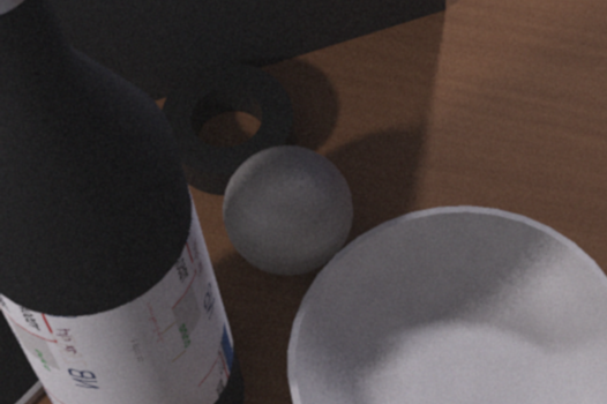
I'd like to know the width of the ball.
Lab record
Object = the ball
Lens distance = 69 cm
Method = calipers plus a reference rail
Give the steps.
Distance = 69.0 cm, as given
Opposite edges: (223, 210), (352, 210)
Span in the image = 352 − 223 = 129 px
Focal length ≈ 1710 px
Real span = distance × span in the image ÷ focal length = 69.0 × 129 ÷ 1710 = 5.2 cm
